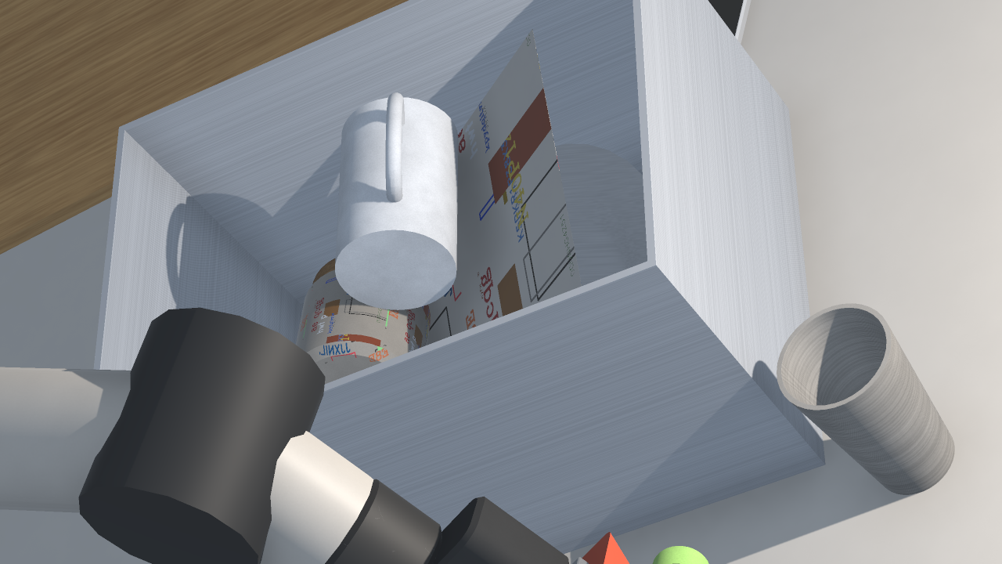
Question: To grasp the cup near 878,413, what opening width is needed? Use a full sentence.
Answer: The width of the cup near 878,413 is 0.06 metres.

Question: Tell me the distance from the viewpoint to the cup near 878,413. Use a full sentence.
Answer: The depth of the cup near 878,413 is 1.62 metres.

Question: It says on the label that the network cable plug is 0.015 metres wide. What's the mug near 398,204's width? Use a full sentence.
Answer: The width of the mug near 398,204 is 0.07 metres.

